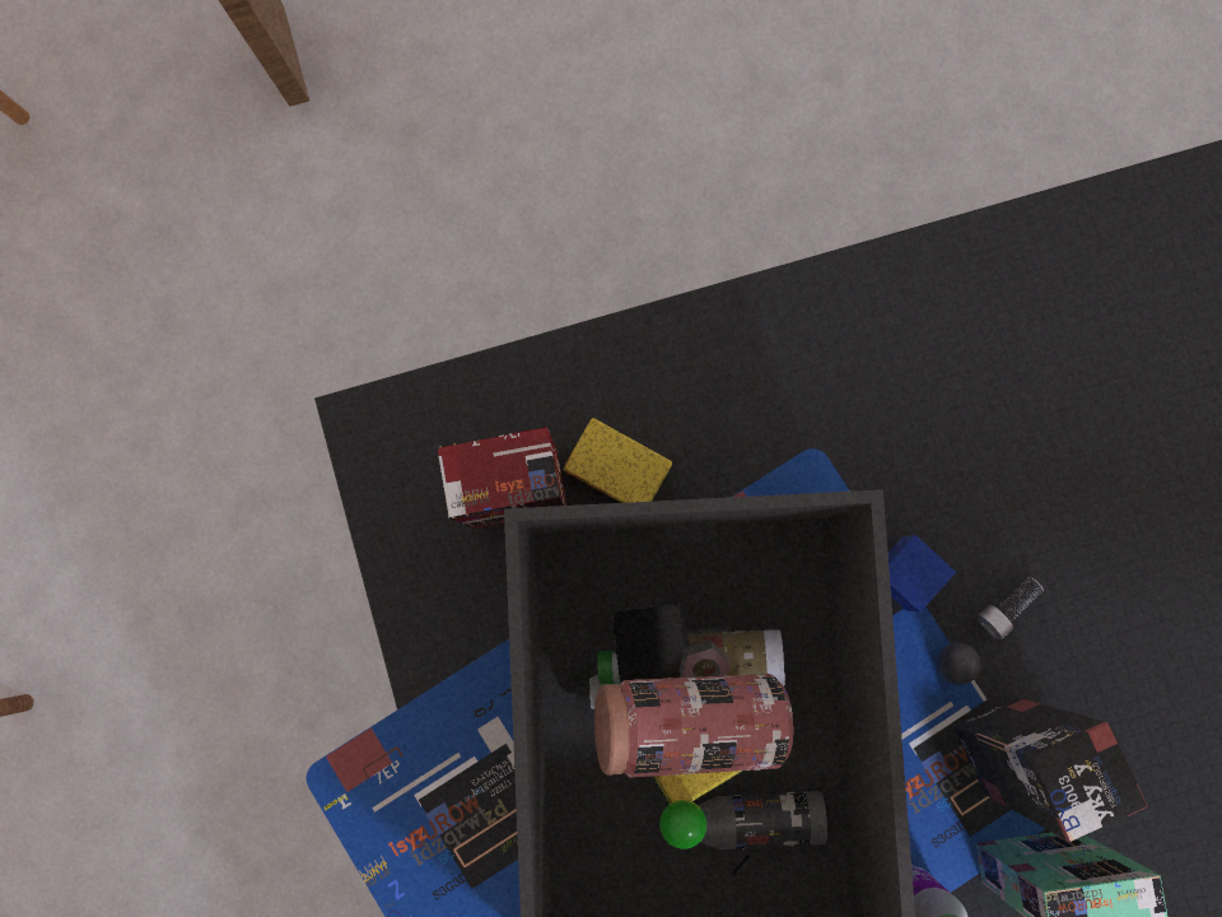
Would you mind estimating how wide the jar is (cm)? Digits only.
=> 7.3
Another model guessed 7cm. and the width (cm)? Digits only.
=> 7.3
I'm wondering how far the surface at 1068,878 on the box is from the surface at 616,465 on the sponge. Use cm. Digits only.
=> 52.7
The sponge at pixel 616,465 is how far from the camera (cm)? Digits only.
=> 112.1
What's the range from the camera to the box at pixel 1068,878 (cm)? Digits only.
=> 95.8
